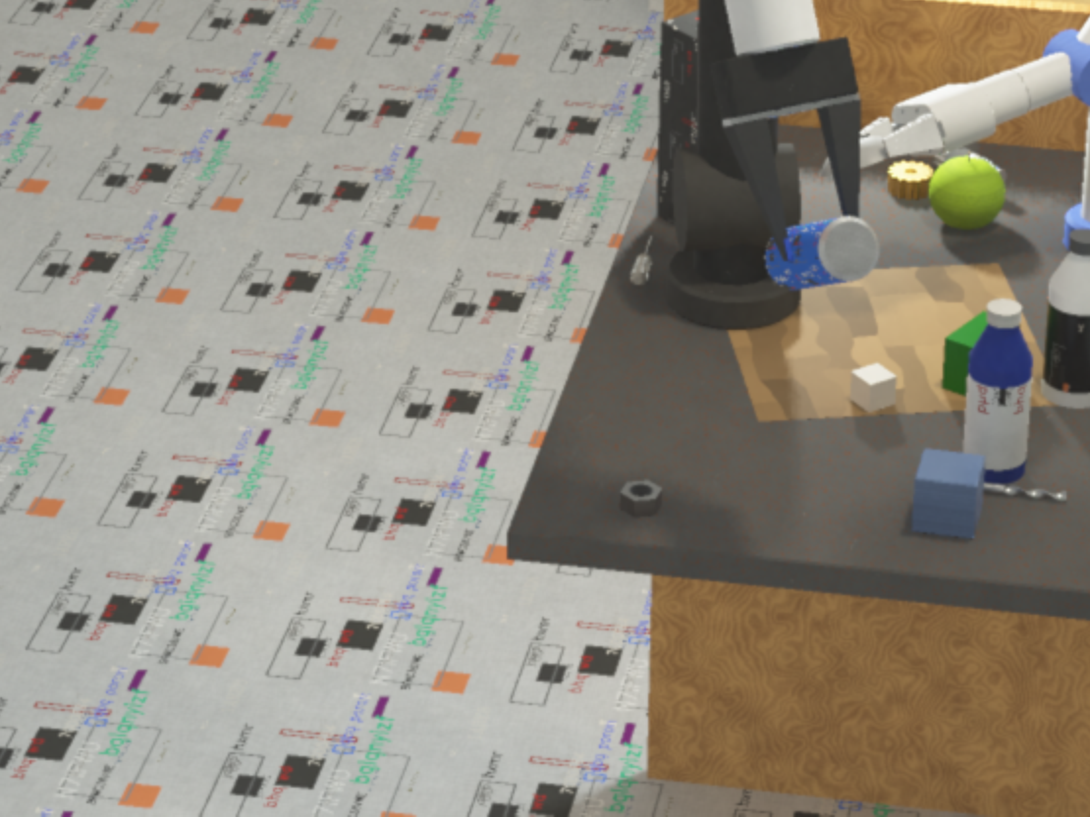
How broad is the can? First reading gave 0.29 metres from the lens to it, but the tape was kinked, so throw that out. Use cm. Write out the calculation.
Distance from the camera ~ 325.4 cm
Edges: (815, 222), (828, 284)
Span in pixels = sqrt((828 - 815)**2 + (284 - 222)**2) = 63 px
Focal length ~ 4000 px
Real span = distance from the camera * span in pixels / focal length = 325.4 * 63 / 4000 = 5.1 cm
